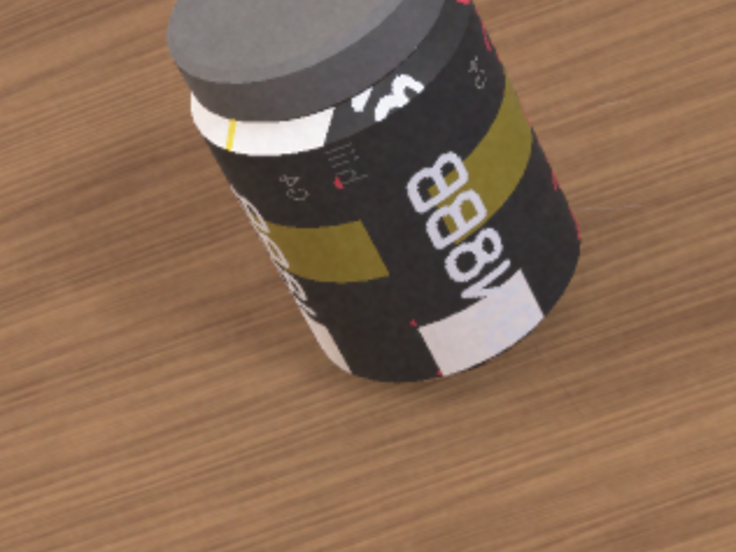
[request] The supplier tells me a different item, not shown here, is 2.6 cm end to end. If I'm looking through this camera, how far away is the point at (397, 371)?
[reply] 65.9 cm
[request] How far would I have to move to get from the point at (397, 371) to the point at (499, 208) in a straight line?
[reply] 4.6 cm
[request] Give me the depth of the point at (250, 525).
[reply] 65.6 cm
